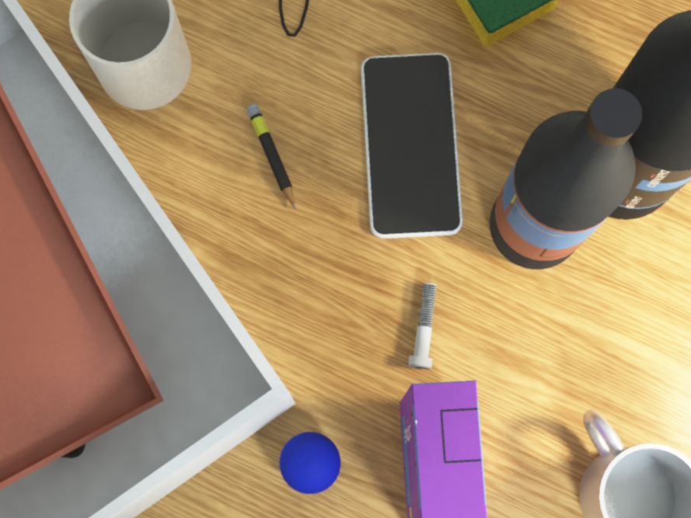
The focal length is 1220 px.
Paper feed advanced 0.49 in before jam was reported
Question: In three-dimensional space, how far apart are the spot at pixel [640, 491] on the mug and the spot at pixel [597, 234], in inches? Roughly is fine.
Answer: 8 in.

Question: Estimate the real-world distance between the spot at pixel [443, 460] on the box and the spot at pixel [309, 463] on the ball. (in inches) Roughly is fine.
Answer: 6 in.

